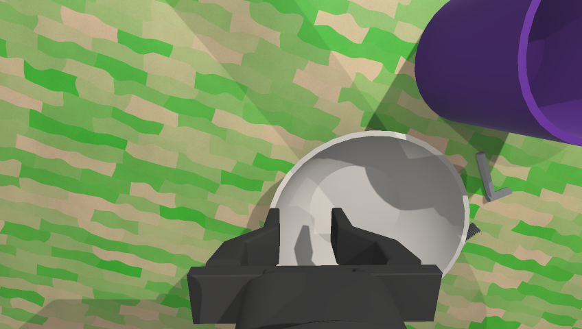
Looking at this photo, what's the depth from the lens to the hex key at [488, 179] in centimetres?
About 19.1 cm
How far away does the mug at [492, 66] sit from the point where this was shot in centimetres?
About 11 cm
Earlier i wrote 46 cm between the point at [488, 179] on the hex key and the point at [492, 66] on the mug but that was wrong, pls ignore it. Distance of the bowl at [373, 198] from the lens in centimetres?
About 19.4 cm
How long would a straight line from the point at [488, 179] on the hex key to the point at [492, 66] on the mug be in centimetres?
About 11.1 cm
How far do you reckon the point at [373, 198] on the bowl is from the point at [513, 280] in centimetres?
About 14.4 cm
